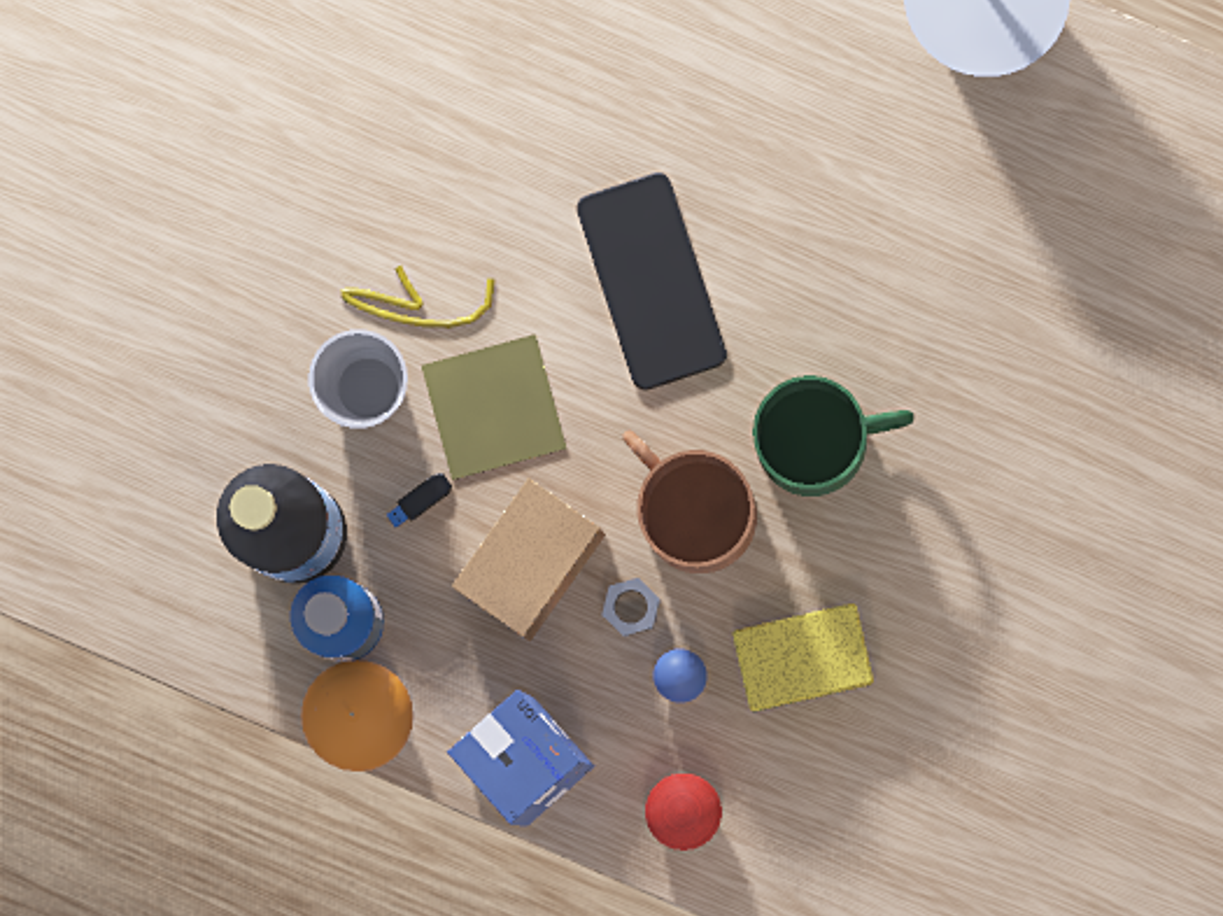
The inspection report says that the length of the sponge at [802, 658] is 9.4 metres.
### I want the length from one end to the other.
About 0.09 metres, going by the photo. Is 9.4 metres a typo?

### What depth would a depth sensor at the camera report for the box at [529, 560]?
4.25 metres

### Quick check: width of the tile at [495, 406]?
0.09 metres

